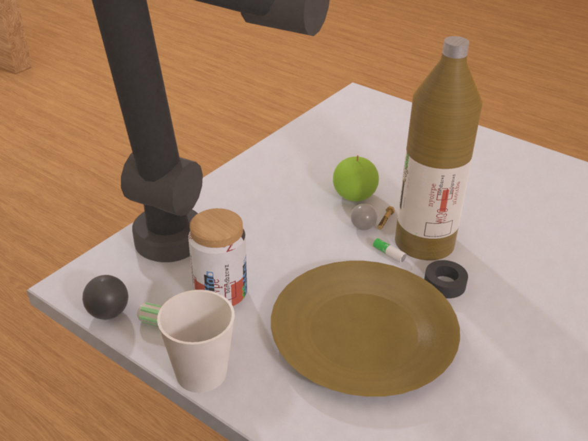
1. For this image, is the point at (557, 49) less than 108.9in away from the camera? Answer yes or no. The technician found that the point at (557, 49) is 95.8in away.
yes
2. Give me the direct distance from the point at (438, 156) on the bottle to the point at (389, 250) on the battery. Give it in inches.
4.9in
